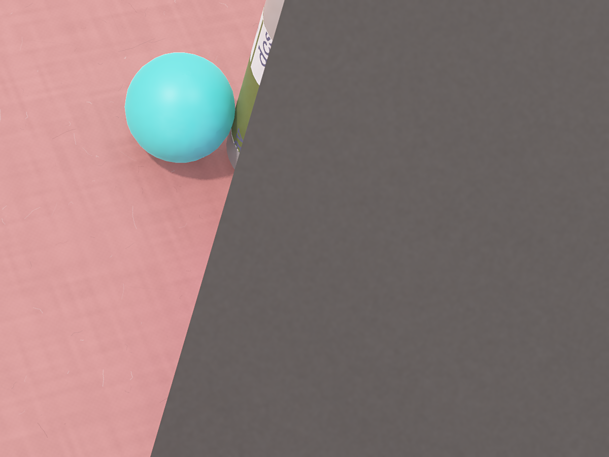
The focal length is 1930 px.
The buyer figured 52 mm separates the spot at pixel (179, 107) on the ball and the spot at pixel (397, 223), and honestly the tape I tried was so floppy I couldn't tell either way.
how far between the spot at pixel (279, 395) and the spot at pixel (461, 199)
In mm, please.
144 mm
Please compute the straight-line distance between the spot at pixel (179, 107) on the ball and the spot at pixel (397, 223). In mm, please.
453 mm
